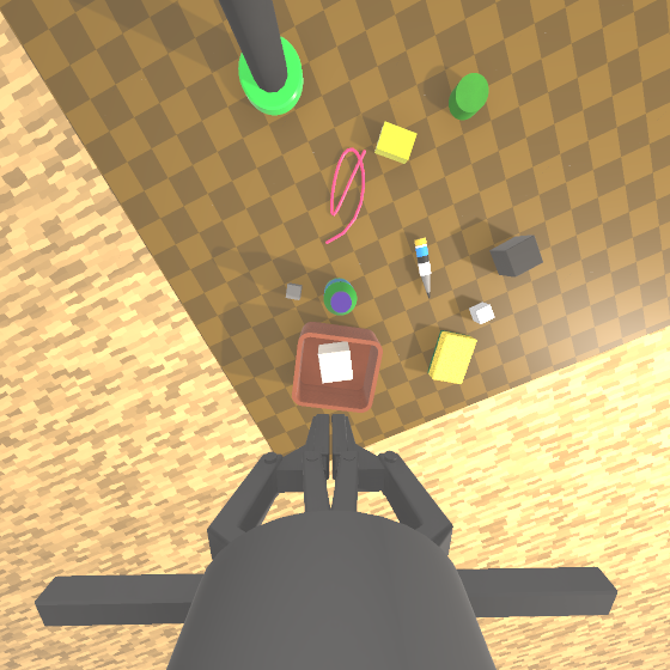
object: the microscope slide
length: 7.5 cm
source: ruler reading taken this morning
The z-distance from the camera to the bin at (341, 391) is 55 cm.
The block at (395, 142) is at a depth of 43 cm.
